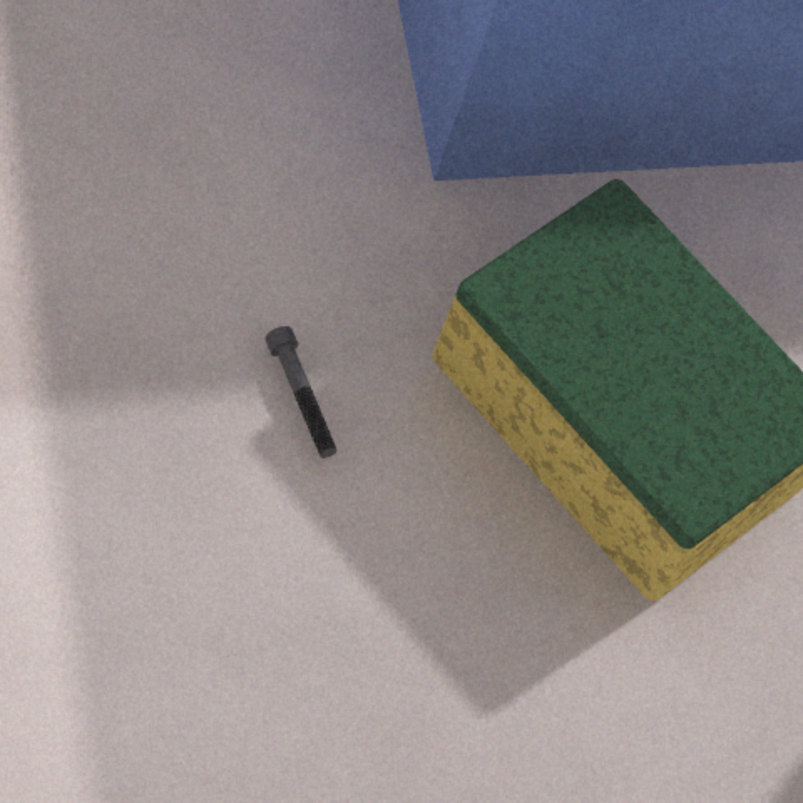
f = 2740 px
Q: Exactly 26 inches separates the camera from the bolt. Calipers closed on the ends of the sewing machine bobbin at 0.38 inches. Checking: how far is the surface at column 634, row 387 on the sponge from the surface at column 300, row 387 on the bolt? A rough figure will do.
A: Between the surface at column 634, row 387 on the sponge and the surface at column 300, row 387 on the bolt, the distance is 3 inches.
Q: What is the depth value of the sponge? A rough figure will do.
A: The sponge sits 25 inches from the camera.
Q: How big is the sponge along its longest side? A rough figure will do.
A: The span of the sponge along its longest direction is 4 inches.
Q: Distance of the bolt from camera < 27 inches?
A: yes
